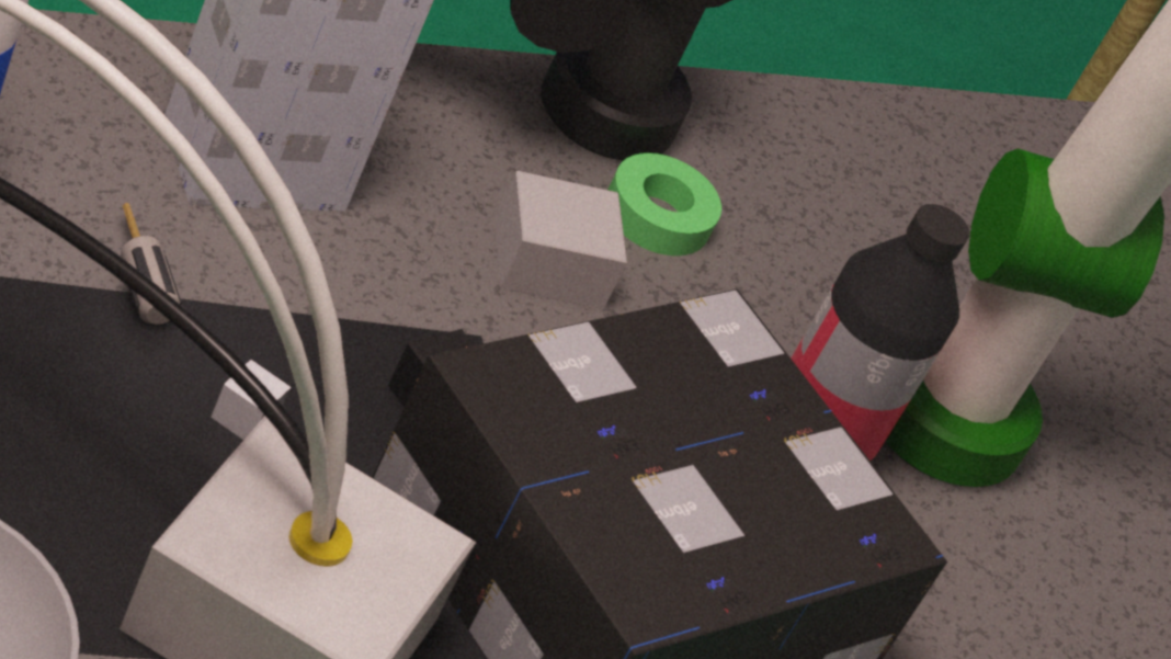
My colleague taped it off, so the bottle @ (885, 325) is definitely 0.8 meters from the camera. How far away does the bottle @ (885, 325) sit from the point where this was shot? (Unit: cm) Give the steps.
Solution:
Depth = 80.0 cm, as given
There's nothing to calculate: the depth is 80.0 cm.
